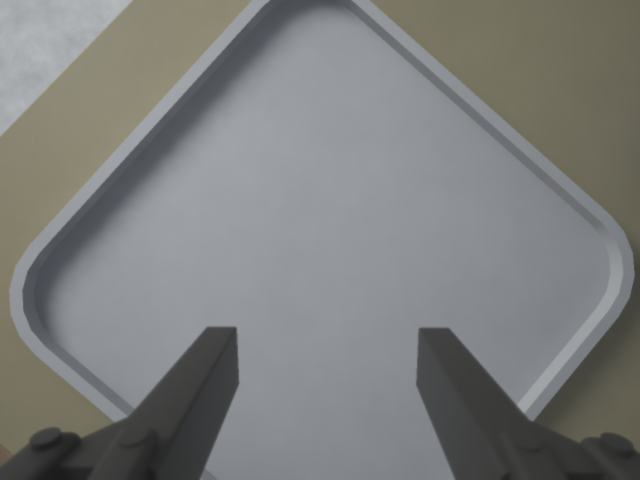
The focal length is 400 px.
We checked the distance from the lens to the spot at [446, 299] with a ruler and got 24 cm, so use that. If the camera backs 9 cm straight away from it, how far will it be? 33 cm.
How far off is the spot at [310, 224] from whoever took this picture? Roughly 23.7 cm.
